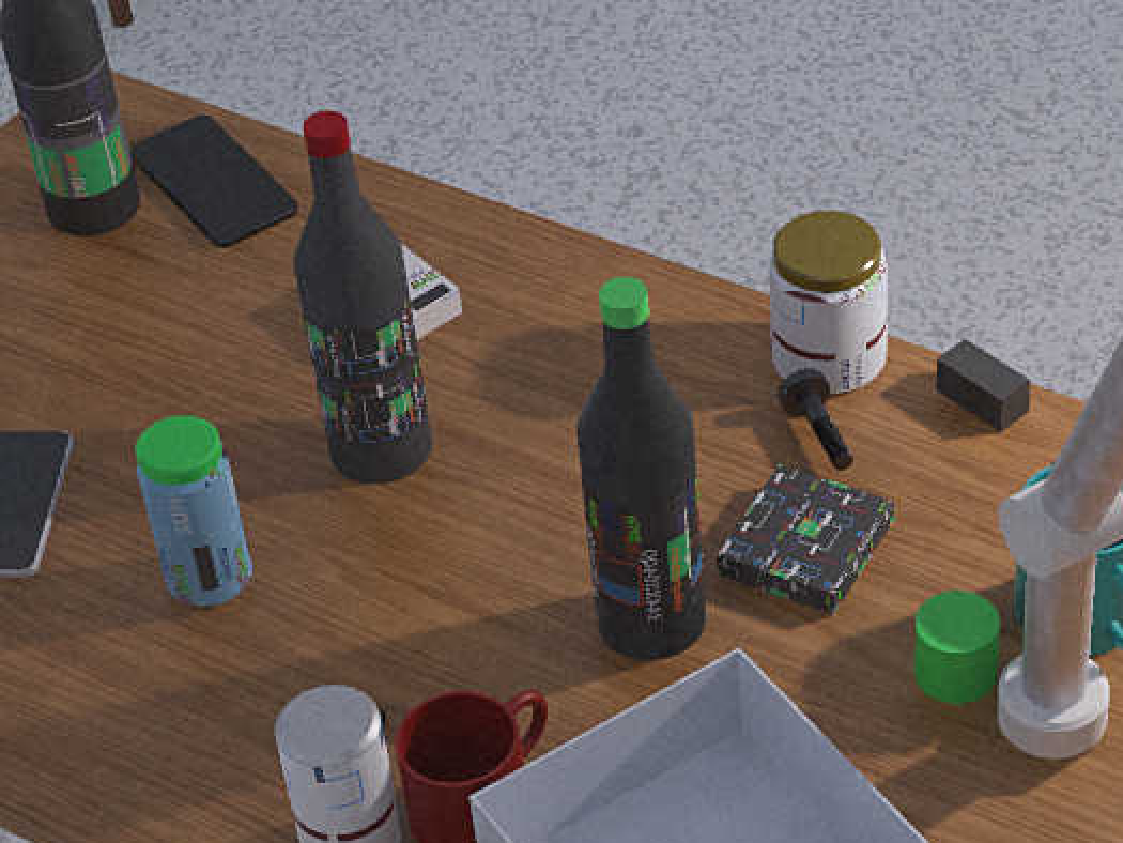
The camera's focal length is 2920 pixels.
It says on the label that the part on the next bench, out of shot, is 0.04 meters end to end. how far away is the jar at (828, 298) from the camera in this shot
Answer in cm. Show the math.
Actual size ≈ 12.2 cm
Edges: (826, 210), (826, 377)
Size in pixels = 377 - 210 = 167 px
Distance from the camera = focal length × actual size / size in pixels = 2920 × 12.2 / 167 = 213.3 cm
